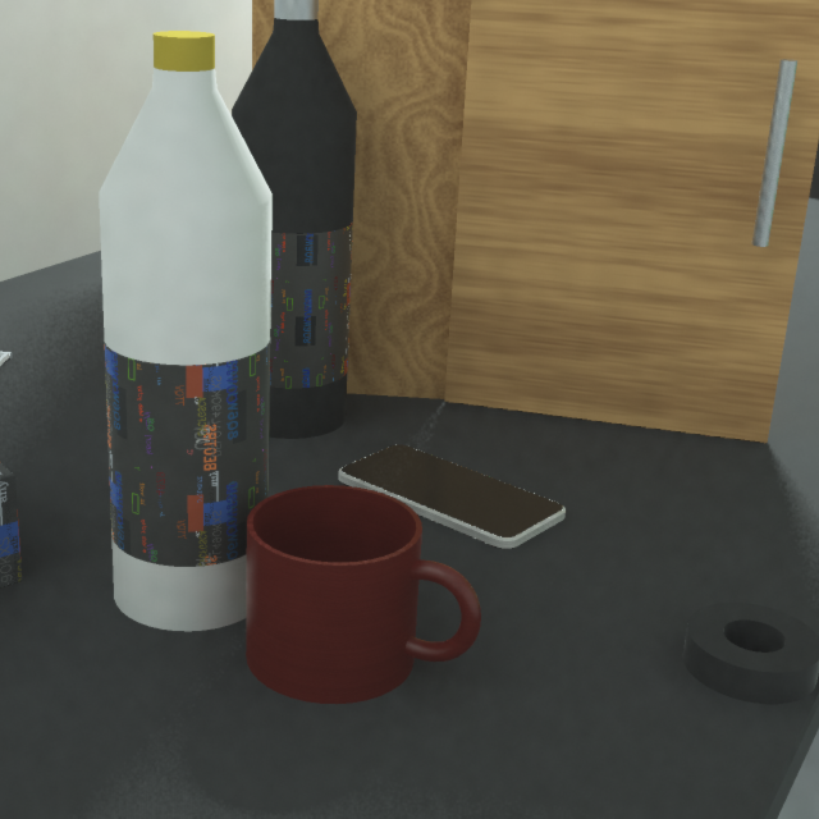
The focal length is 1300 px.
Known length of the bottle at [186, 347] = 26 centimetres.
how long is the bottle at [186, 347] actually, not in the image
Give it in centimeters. 26 centimetres.
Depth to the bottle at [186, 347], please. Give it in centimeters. 53.8 centimetres.
